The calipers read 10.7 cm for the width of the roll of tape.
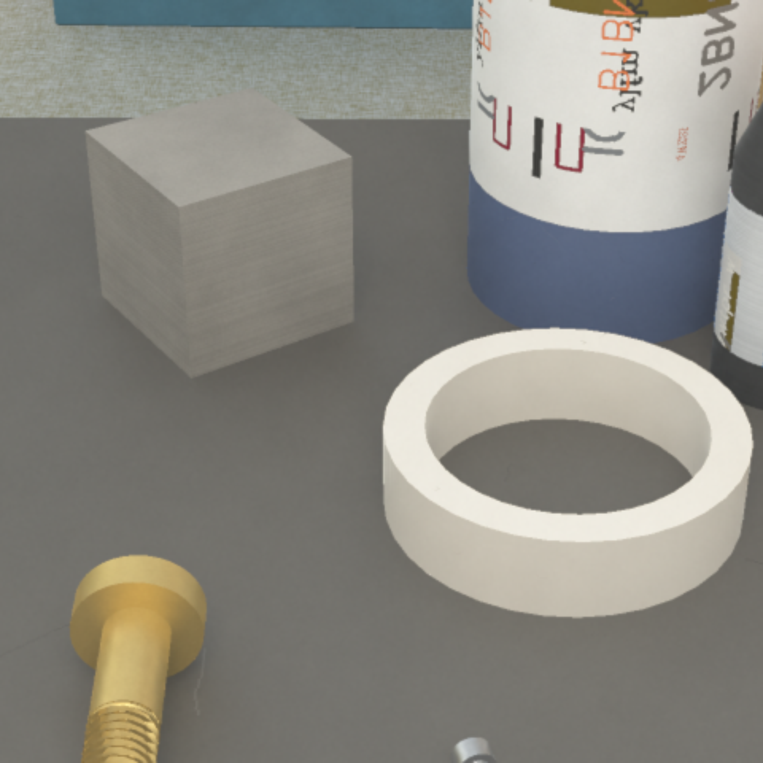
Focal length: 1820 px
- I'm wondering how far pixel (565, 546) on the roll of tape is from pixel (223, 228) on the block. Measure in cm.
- 16.9 centimeters
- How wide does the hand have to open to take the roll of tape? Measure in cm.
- 10.7 centimeters
